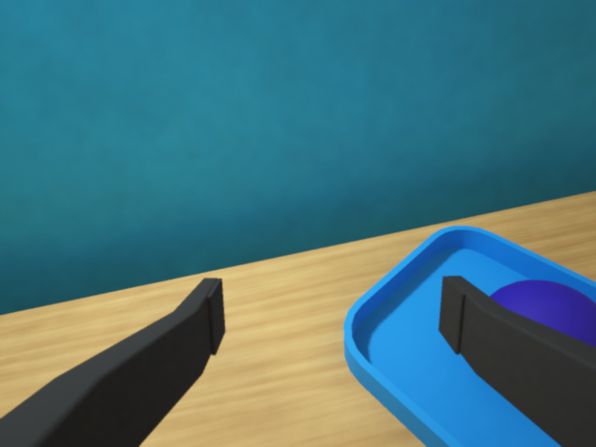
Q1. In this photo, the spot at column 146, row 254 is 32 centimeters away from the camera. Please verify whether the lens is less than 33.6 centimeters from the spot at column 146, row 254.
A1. Yes.

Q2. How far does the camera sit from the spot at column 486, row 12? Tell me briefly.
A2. The distance between the lens and the spot at column 486, row 12 is 24 centimeters.

